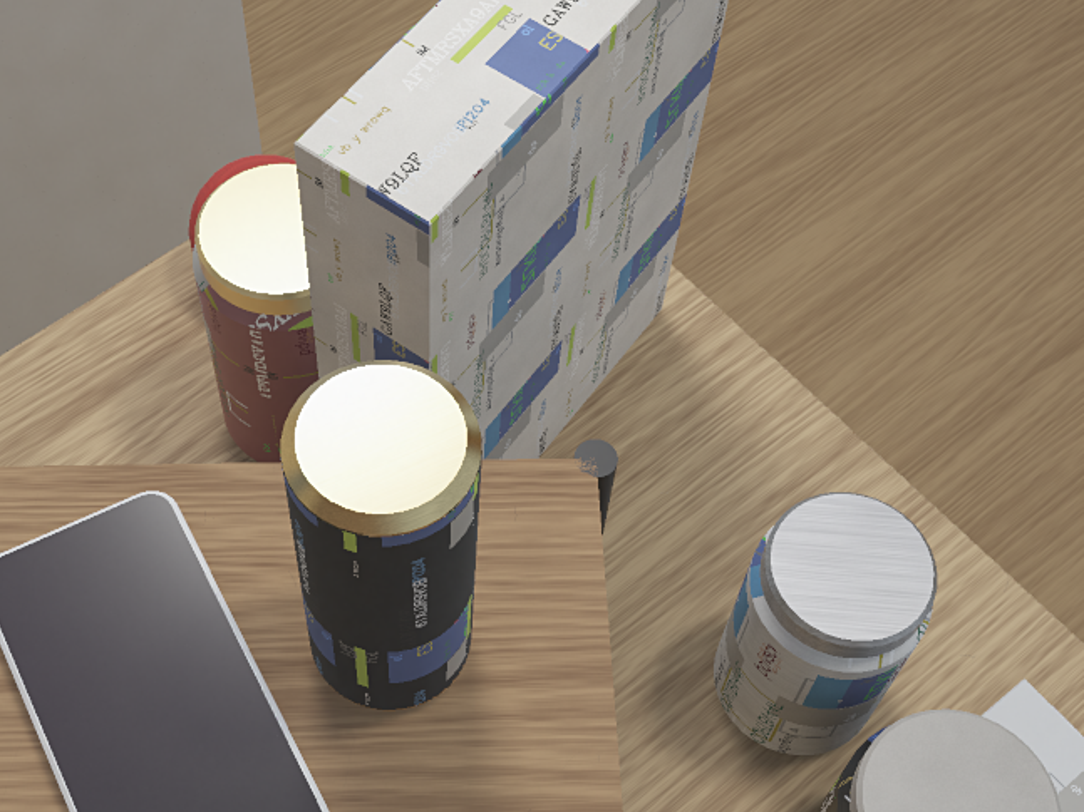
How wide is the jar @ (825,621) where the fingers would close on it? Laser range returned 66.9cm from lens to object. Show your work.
Distance from the camera: about 66.9 cm (given)
Opposite edges: (743, 583), (903, 663)
Apparent size = sqrt((903 - 743)^2 + (663 - 583)^2) = 179 px
Focal length: about 1670 px
True size = distance from the camera * apparent size / focal length = 66.9 * 179 / 1670 = 7.2 cm
